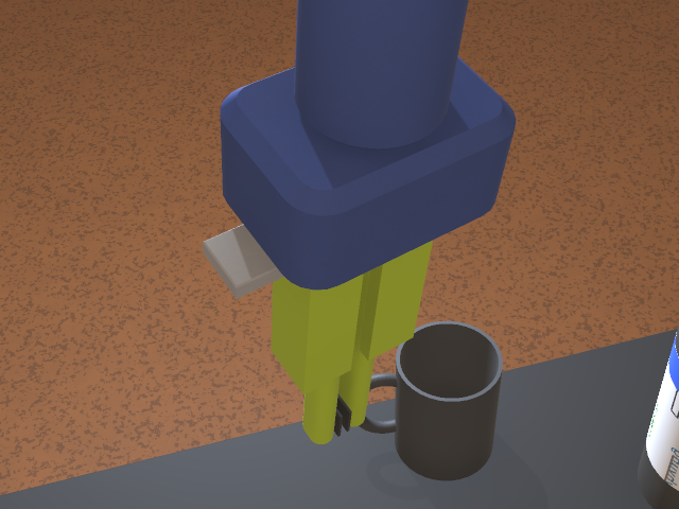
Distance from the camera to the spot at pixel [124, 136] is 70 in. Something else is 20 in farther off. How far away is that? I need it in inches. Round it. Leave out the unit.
90

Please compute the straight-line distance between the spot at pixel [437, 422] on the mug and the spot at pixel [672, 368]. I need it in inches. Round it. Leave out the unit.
5

